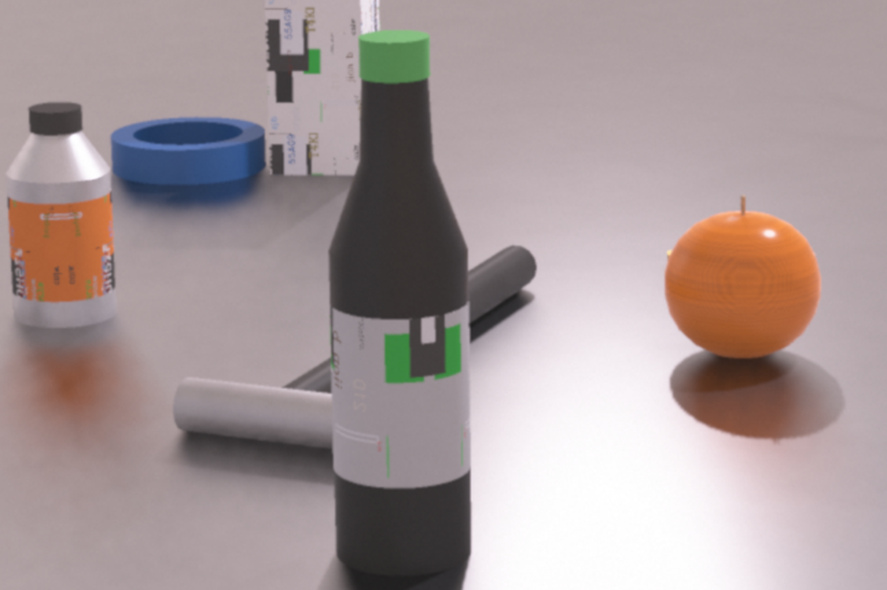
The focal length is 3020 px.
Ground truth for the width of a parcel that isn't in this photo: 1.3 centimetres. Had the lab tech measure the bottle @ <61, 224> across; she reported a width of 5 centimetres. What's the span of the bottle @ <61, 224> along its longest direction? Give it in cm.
It's 11 centimetres long.
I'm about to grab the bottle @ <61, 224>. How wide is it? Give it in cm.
5 centimetres
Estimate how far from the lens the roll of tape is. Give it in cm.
The depth is 176 centimetres.
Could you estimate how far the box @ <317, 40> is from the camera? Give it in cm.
176 centimetres.
